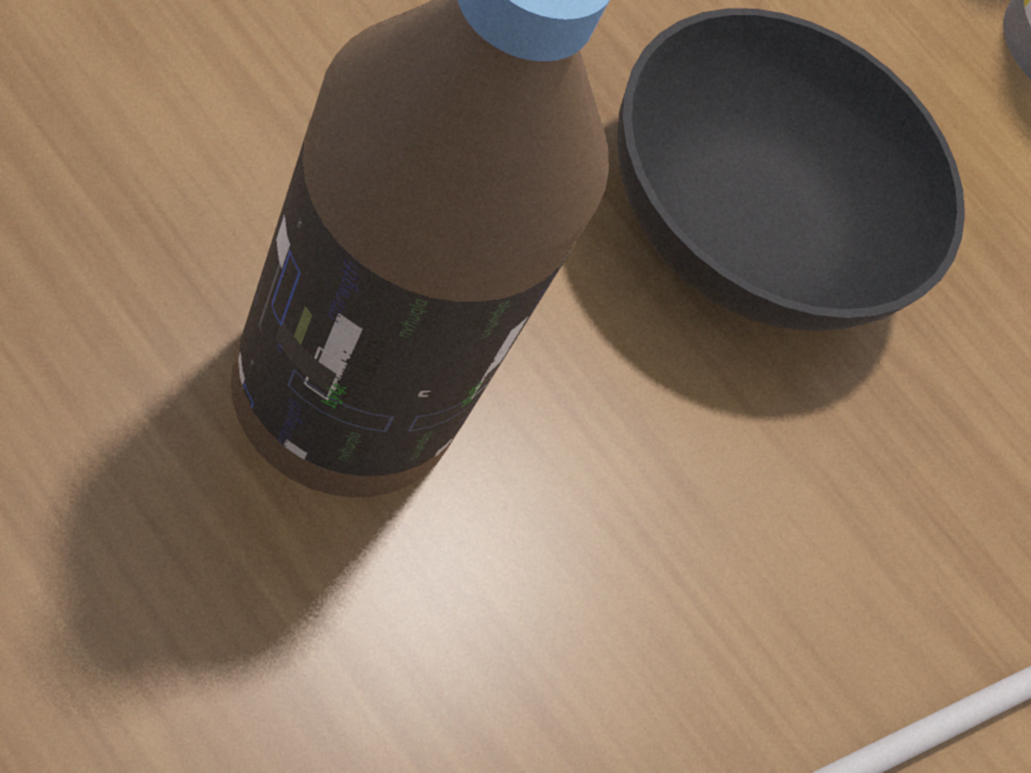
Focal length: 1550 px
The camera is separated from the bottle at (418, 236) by 34 cm.
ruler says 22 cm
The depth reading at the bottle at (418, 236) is 22 cm.
